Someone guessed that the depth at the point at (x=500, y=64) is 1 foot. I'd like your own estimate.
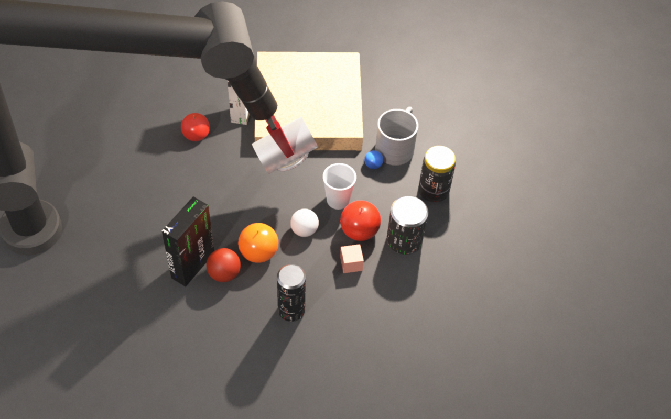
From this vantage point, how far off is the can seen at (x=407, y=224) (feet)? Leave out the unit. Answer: 6
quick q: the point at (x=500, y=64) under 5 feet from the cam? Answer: no
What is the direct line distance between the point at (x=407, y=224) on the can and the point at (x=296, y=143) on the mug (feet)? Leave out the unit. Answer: 1
